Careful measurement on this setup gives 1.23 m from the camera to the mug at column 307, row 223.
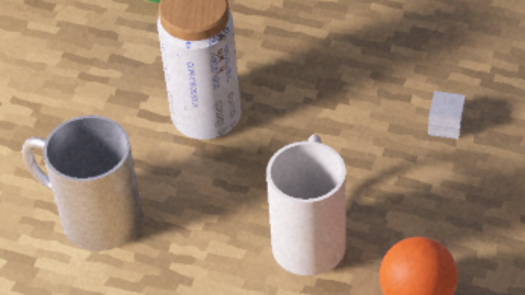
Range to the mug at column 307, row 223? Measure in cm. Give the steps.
Distance from the camera = 123.0 cm, as given
No estimate is needed, so the answer is 123.0 cm.
